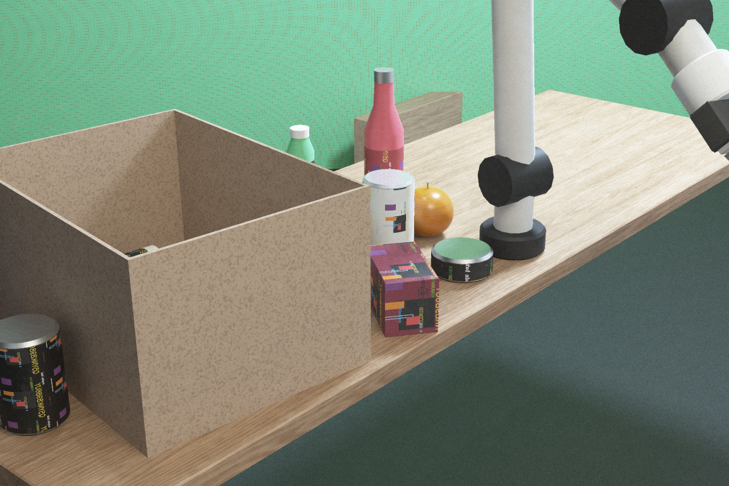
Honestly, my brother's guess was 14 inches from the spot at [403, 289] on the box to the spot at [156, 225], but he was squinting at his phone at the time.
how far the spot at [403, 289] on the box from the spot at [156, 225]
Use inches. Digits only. 15
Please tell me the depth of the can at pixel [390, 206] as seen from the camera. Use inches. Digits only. 61
